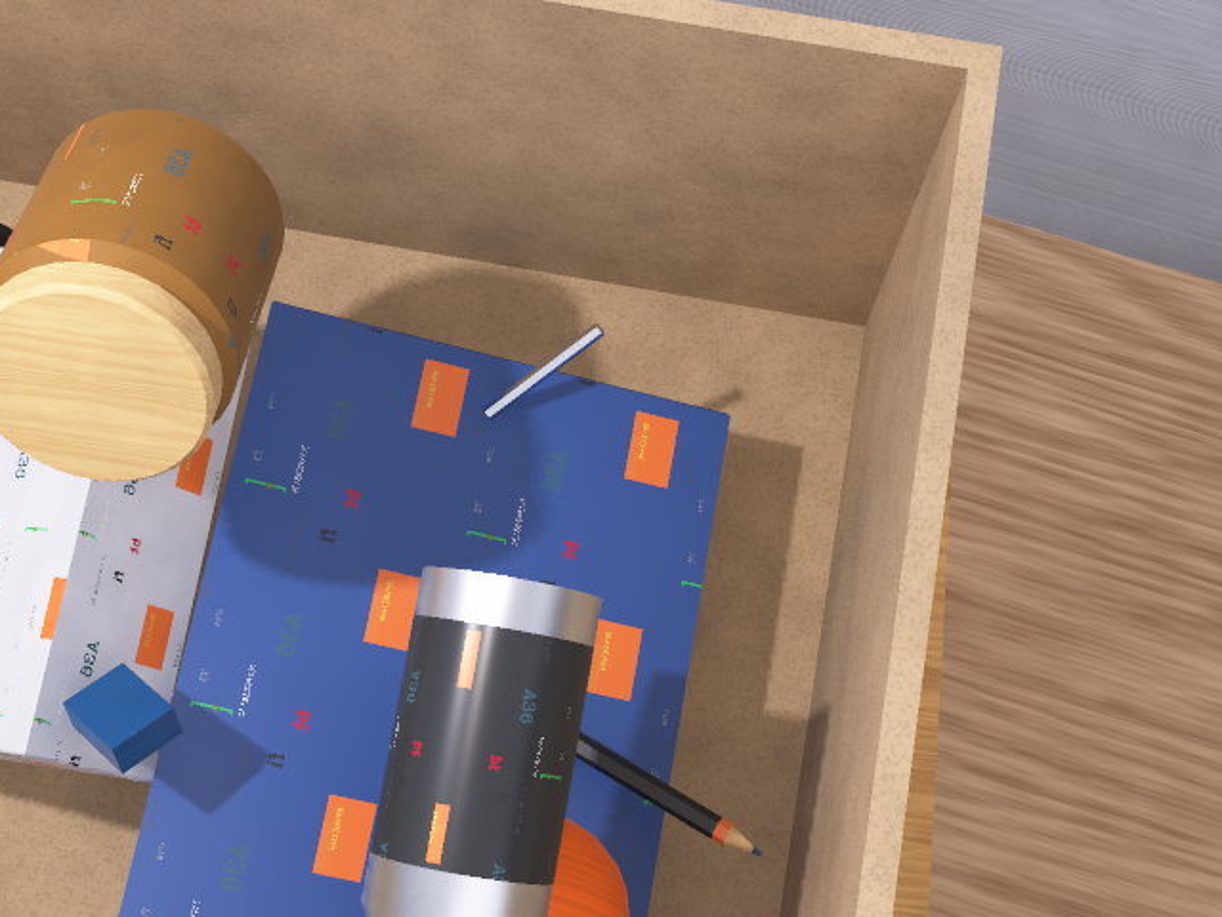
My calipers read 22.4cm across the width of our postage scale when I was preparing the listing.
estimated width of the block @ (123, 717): 2.6cm
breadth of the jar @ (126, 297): 7.9cm
